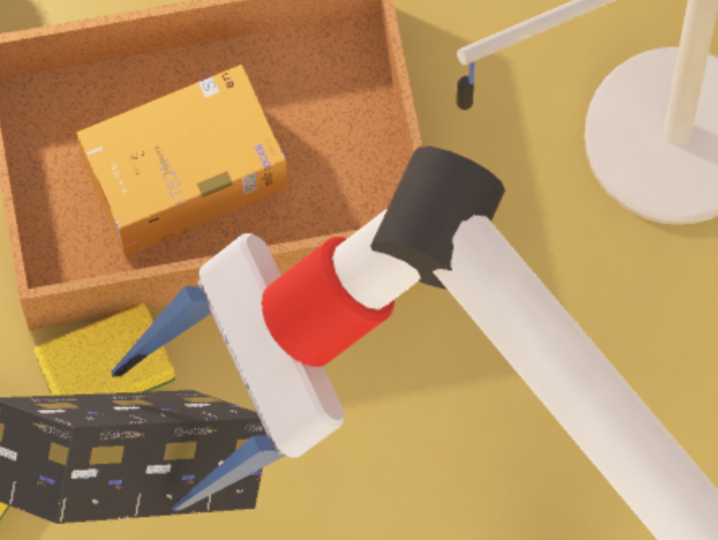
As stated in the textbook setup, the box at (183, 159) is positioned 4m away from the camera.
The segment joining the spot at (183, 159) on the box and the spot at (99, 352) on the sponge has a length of 0.21m.
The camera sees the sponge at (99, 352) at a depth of 4m.
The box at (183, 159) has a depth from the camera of 4m.
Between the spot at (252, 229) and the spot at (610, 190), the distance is 0.36m.
